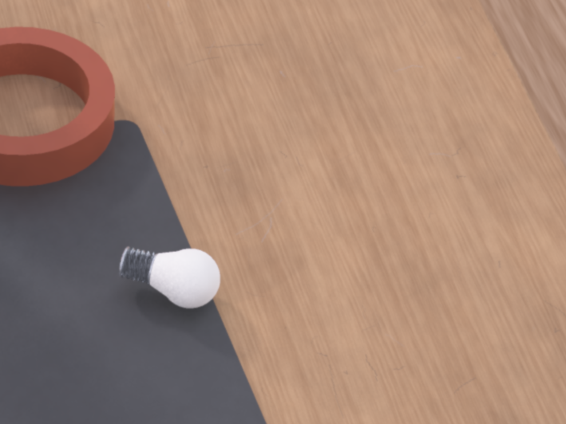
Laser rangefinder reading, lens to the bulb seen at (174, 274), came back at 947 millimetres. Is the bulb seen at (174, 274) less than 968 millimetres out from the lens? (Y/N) Y.
